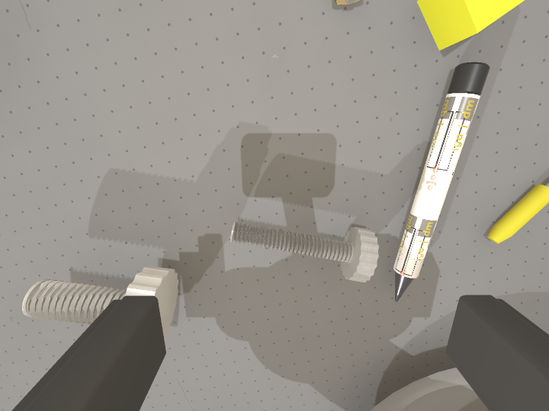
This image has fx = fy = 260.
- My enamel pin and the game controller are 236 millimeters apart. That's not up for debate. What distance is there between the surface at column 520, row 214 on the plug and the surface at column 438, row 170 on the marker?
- Approx. 58 millimeters.
